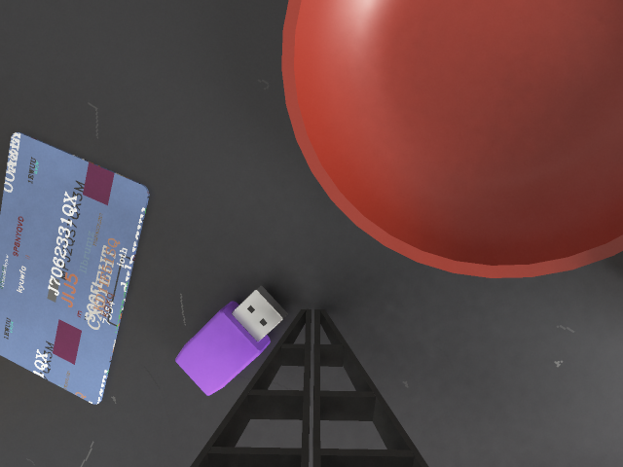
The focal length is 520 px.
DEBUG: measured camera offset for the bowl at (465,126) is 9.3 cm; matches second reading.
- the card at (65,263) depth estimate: 12.9 cm
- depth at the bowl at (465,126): 9.3 cm
